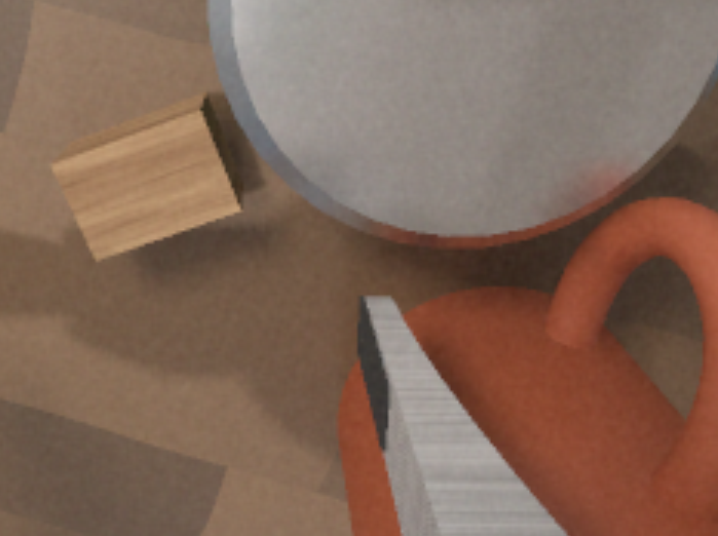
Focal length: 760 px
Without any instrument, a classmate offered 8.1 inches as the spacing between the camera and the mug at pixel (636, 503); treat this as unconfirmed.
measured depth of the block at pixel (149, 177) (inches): 5.5
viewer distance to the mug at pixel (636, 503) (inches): 4.7
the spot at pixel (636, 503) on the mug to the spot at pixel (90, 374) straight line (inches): 4.5
